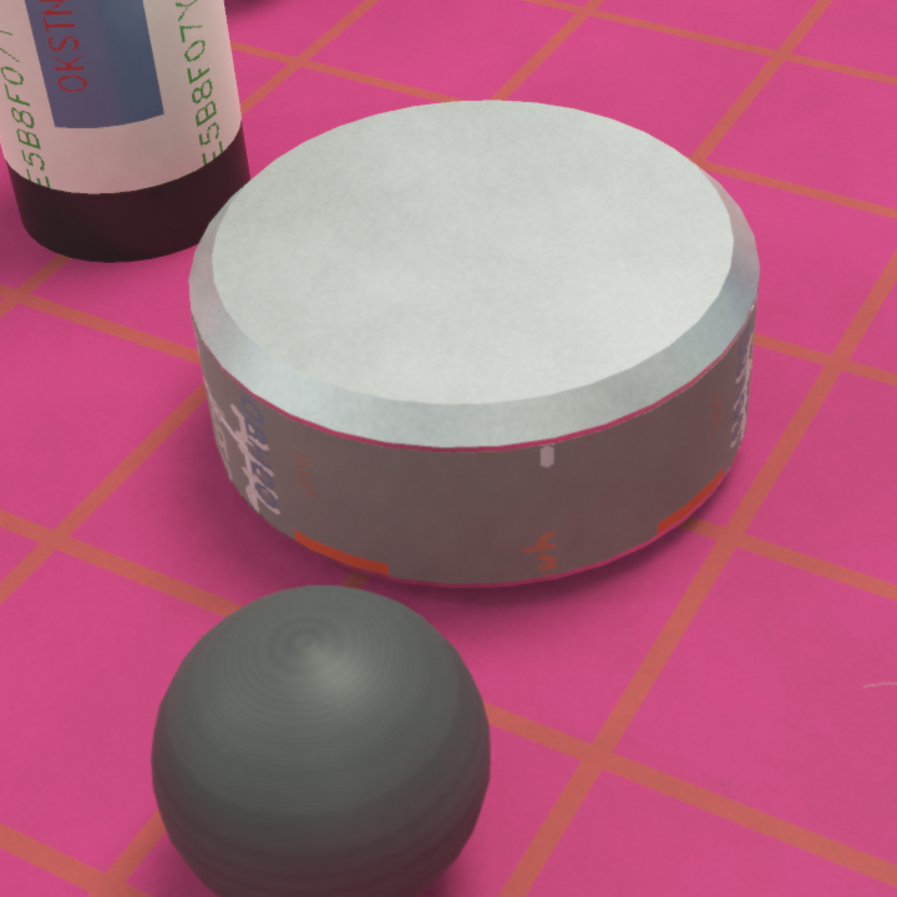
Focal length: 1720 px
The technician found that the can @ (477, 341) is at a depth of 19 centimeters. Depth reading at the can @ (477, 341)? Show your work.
Depth ~ 19.0 cm (your figure)
No estimate is needed, so the answer is 19.0 cm.
